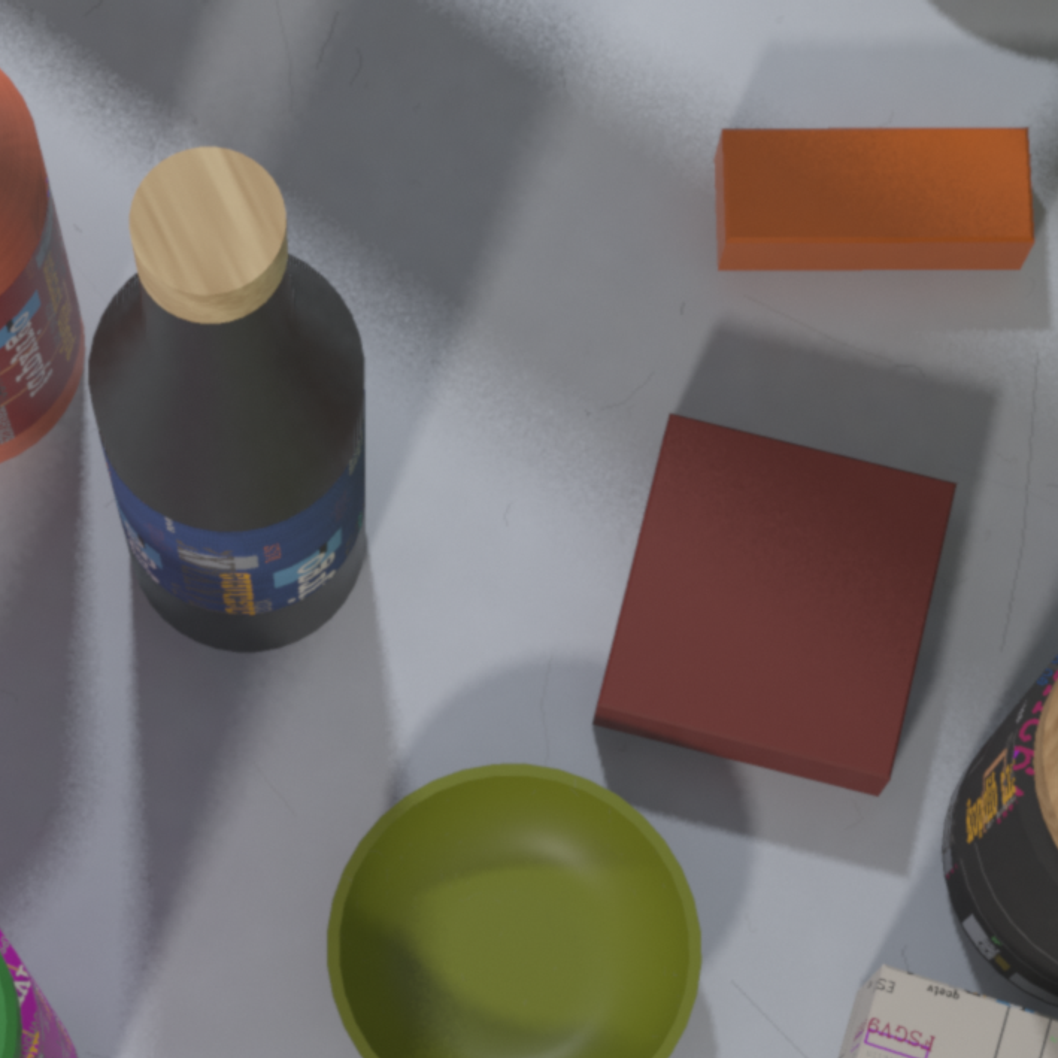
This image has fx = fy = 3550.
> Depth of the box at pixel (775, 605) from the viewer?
87 centimetres.
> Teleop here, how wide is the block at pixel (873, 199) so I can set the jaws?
4 centimetres.
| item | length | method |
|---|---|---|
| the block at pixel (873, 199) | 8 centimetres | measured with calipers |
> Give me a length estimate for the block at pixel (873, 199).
8 centimetres.
